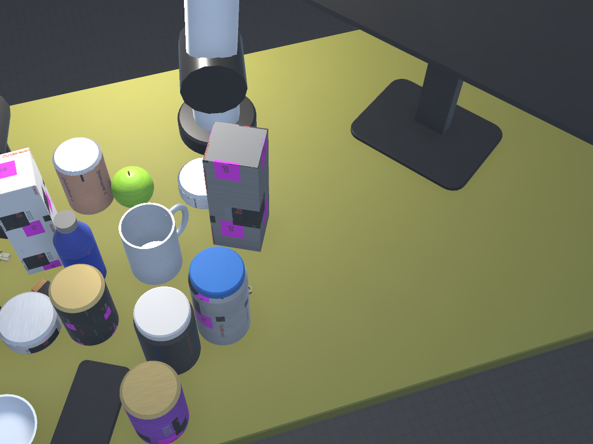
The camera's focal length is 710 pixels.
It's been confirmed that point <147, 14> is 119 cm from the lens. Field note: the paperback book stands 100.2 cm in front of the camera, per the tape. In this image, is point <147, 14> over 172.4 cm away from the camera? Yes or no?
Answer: No.
